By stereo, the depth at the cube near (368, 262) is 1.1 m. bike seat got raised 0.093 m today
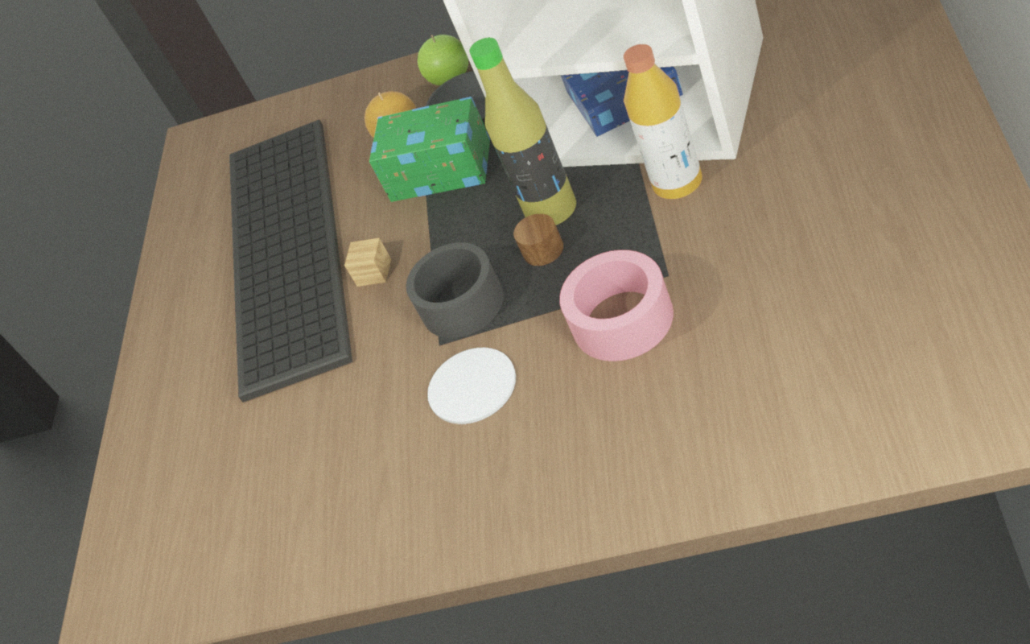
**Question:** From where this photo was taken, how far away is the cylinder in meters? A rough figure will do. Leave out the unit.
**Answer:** 1.1

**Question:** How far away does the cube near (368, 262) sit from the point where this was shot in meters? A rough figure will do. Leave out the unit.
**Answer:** 1.1

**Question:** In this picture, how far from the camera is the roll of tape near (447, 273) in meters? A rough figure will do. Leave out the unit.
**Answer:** 1.1

